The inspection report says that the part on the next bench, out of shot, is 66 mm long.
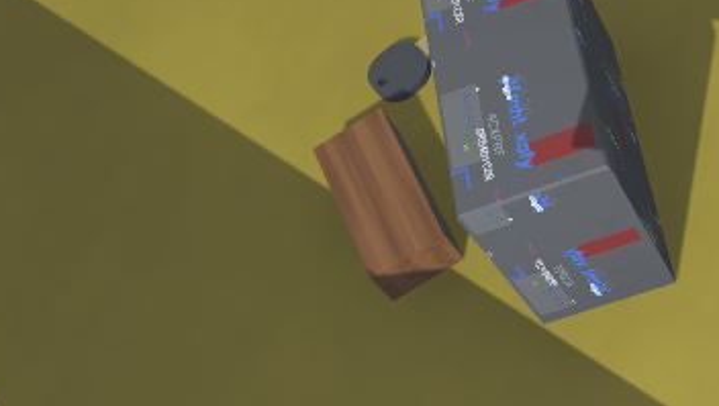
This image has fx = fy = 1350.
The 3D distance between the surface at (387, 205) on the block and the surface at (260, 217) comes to 59 mm.
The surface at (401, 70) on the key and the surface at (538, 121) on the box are 122 mm apart.
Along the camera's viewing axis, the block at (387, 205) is 416 mm out.
